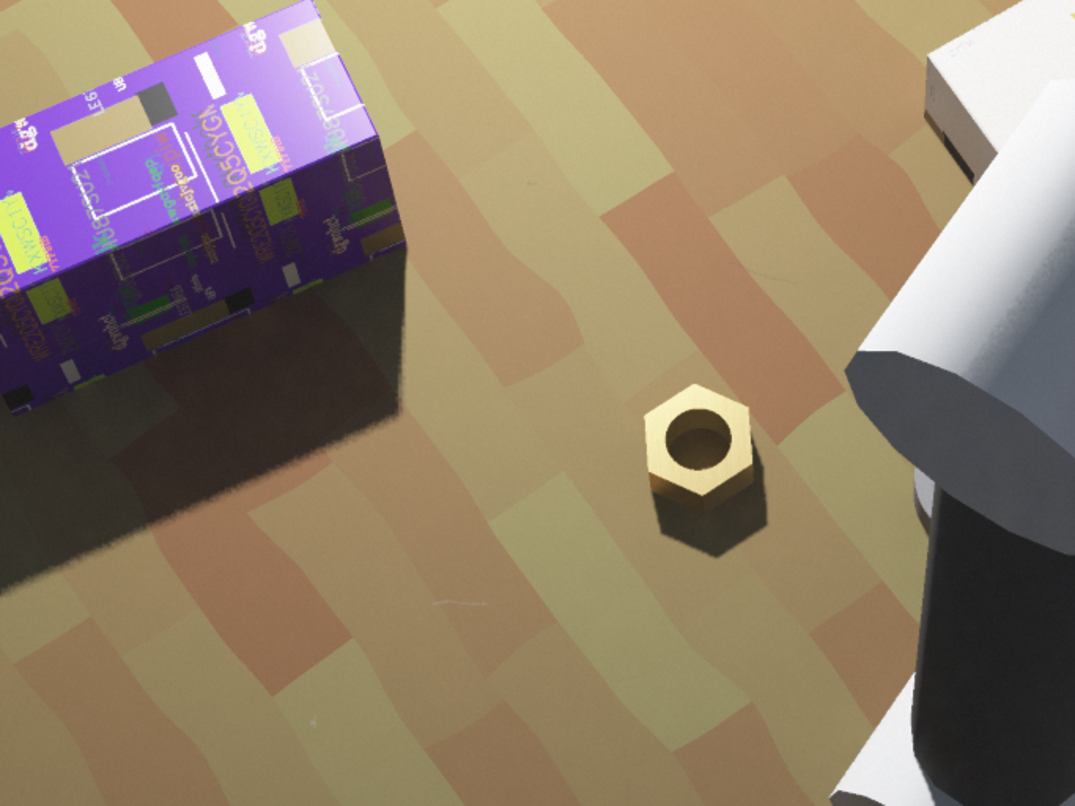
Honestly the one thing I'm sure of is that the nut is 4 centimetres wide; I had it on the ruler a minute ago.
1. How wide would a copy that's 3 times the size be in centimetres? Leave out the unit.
12
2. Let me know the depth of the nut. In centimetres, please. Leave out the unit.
142
